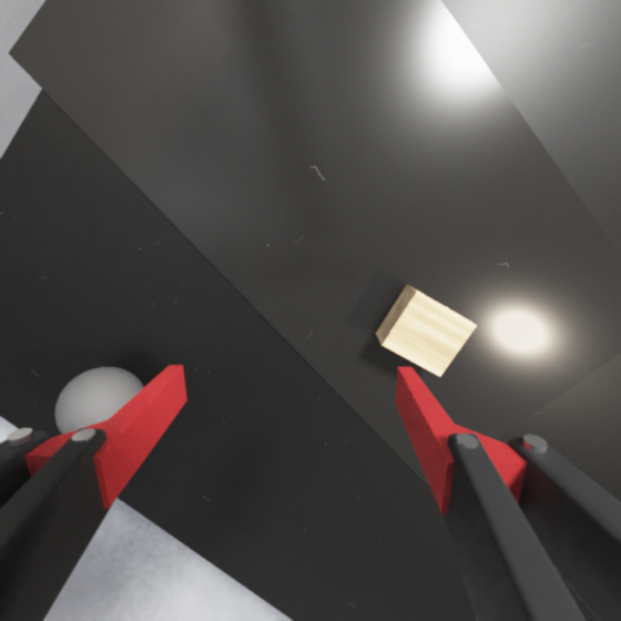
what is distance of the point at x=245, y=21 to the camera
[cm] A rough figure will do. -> 20 cm.
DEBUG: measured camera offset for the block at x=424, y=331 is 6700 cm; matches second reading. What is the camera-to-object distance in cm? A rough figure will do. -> 6700 cm can't be right. It looks like about 22 cm.
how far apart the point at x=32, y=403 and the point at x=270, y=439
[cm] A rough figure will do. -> 20 cm.
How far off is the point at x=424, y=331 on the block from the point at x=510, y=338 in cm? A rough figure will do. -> 8 cm.
